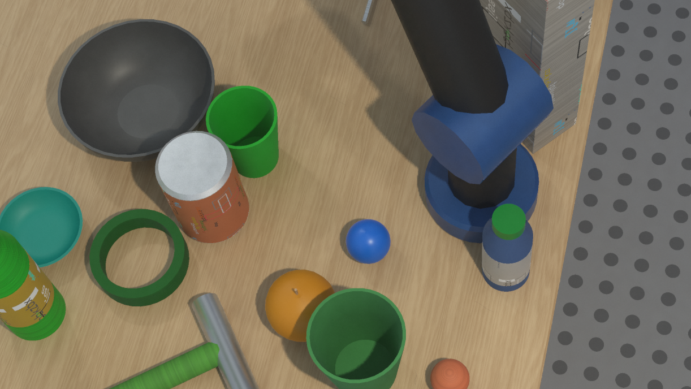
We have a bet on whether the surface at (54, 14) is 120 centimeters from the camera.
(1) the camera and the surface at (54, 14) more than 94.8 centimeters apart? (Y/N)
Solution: Y
